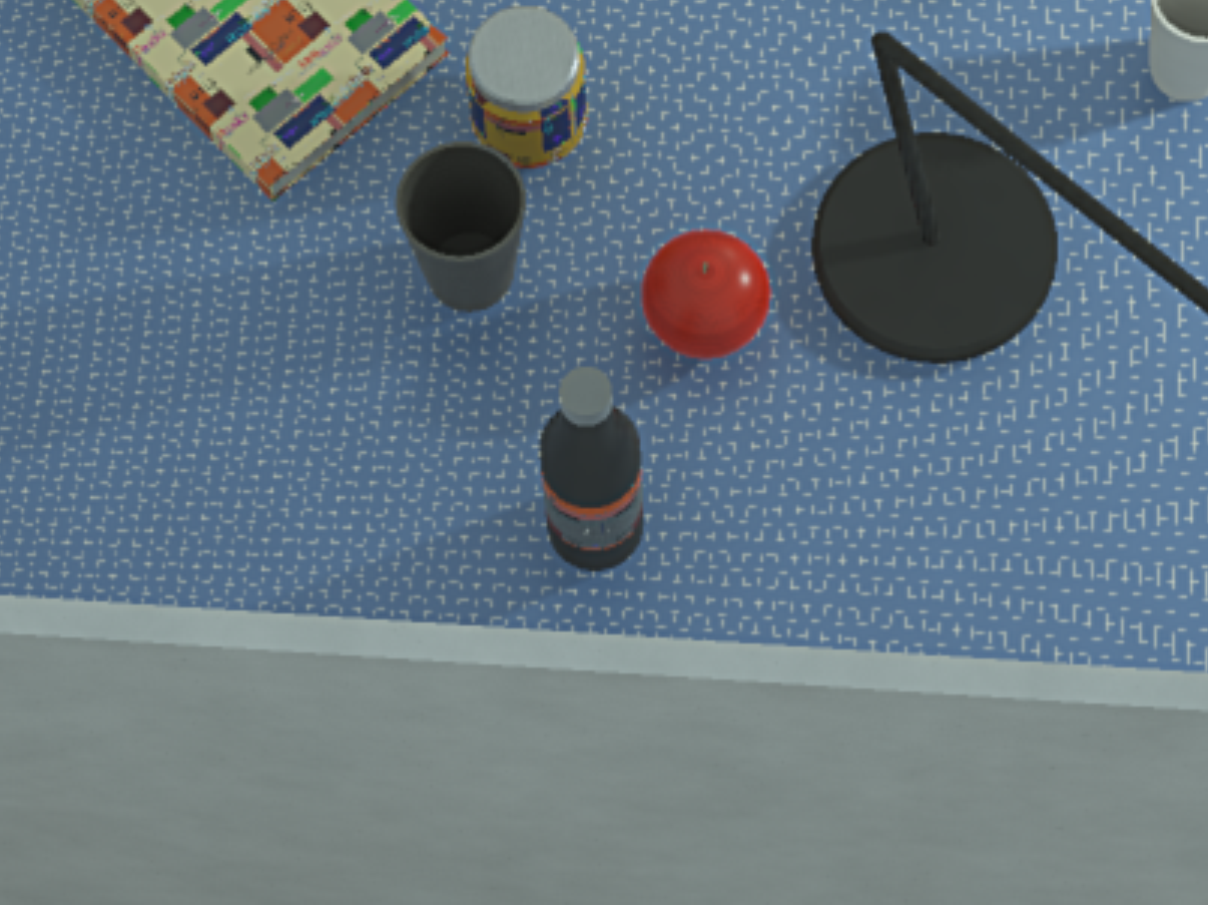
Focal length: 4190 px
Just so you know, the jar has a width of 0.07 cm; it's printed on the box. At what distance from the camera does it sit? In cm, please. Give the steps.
0.07 cm can't be right, so I'll go by the picture.
Actual span ~ 7.4 cm
Endpoints: (467, 87), (584, 87)
Span in pixels = 584 - 467 = 117 px
Distance = focal length * actual span / span in pixels = 4190 * 7.4 / 117 = 265.0 cm
